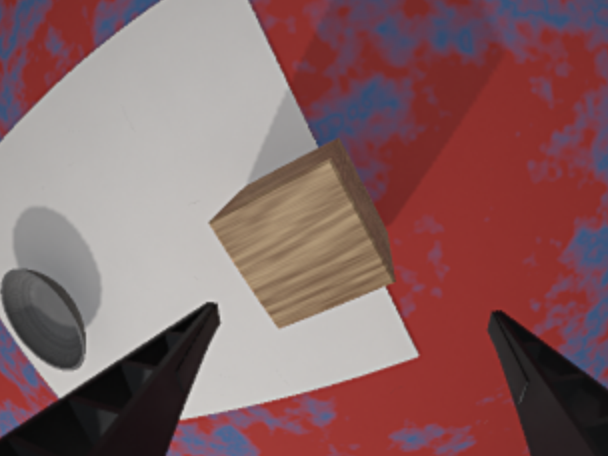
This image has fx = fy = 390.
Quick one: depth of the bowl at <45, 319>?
0.264 meters, roughly.

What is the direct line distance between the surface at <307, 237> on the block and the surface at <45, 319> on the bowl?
Somewhere around 0.253 meters.

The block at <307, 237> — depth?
Approximately 0.148 meters.

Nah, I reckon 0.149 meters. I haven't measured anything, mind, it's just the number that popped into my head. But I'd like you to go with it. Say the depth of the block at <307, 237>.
I'd estimate 0.148 meters.

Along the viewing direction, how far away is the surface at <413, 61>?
0.169 meters.

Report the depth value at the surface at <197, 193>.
I'd estimate 0.209 meters.

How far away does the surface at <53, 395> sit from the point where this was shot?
About 0.313 meters from the camera.

